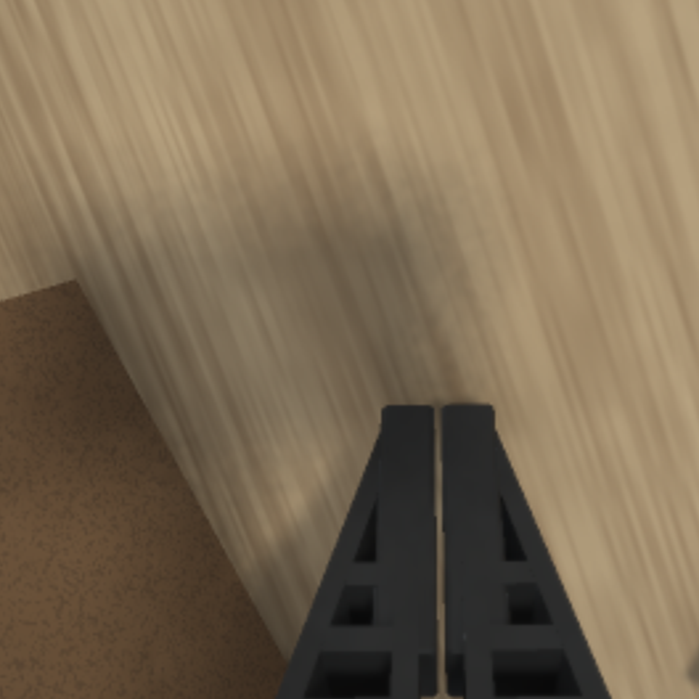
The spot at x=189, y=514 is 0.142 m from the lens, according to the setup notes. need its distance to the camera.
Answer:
0.142 m
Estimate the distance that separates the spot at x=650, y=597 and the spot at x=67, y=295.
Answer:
0.095 m
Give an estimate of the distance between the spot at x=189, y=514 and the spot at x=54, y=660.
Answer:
0.033 m
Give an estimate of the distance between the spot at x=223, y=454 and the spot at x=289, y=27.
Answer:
0.063 m
